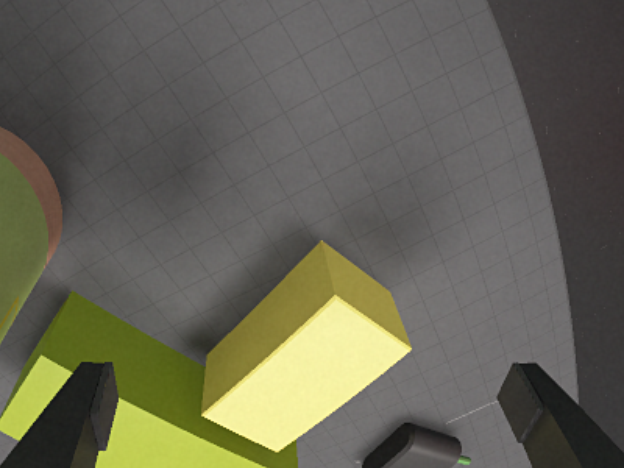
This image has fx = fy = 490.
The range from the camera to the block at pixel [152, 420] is 6.2 inches.
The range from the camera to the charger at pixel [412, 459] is 8.5 inches.
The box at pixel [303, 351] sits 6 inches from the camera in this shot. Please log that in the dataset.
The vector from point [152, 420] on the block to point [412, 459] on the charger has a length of 5.1 inches.
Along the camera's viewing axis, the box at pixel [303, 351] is 6 inches out.
